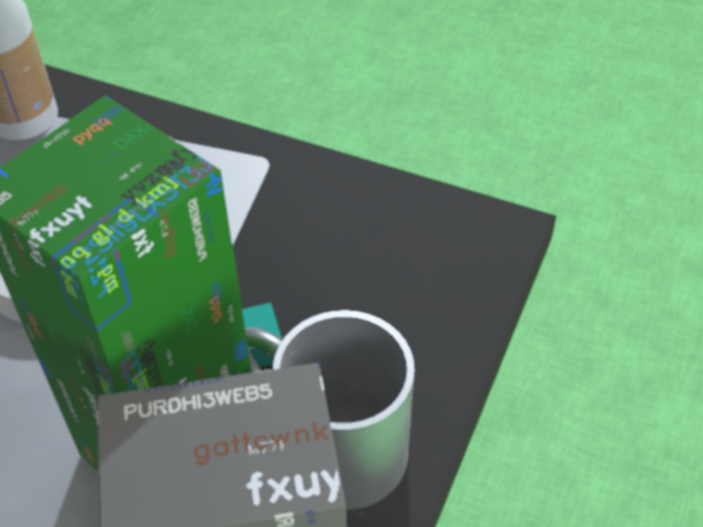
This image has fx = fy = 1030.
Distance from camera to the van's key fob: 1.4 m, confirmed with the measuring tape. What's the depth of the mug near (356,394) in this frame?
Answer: 0.564 m
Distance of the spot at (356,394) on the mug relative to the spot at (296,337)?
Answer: 0.075 m
